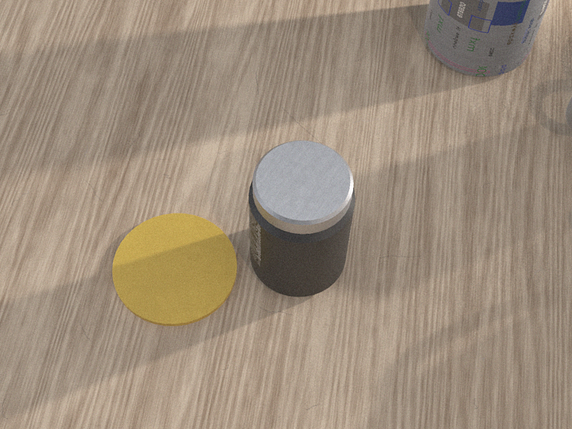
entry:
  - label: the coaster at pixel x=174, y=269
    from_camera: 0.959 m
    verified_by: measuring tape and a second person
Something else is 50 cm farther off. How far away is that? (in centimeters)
145.9 cm
